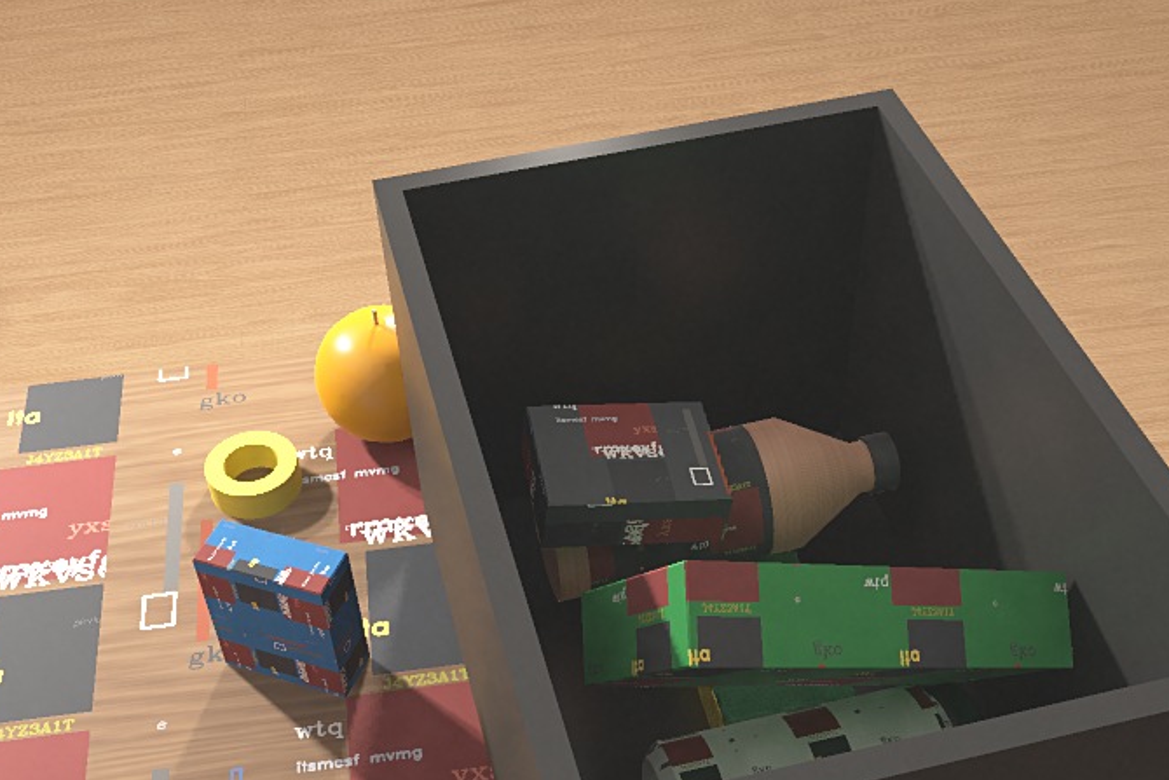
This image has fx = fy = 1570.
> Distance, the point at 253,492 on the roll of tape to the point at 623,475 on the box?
270 mm
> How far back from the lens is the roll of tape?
889 mm
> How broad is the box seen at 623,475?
91 mm
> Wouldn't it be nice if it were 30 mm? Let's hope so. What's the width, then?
91 mm
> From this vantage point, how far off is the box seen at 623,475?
711 mm
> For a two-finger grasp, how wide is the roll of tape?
52 mm
